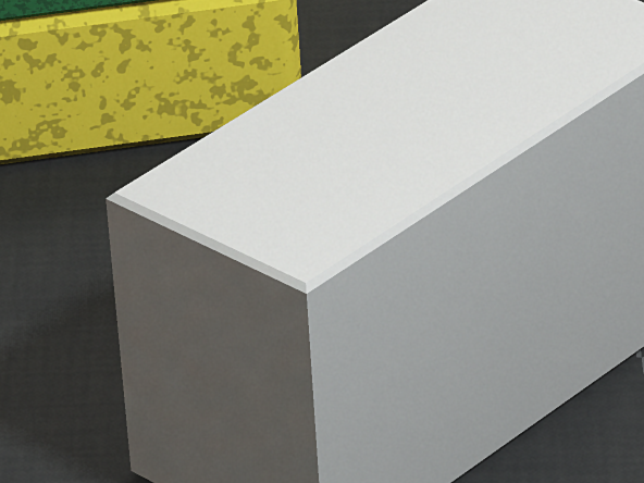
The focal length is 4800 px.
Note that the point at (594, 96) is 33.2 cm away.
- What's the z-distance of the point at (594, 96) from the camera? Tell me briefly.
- The point at (594, 96) is at a depth of 33.2 cm.
